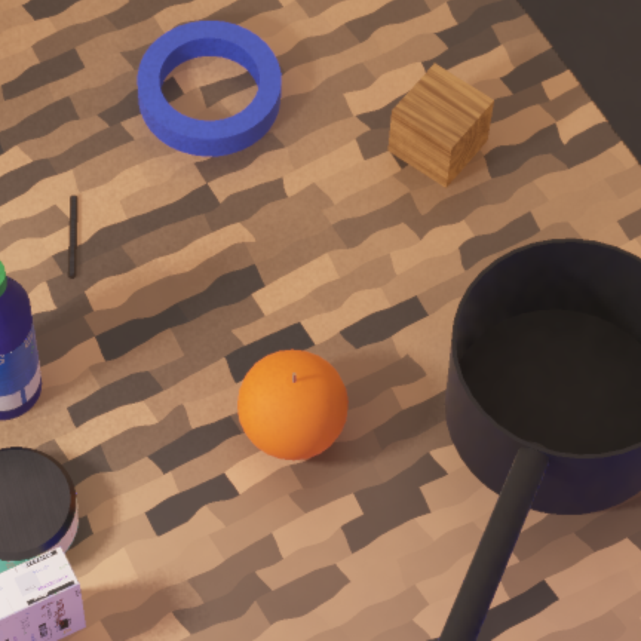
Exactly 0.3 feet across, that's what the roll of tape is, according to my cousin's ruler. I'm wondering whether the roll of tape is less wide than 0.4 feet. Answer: Yes
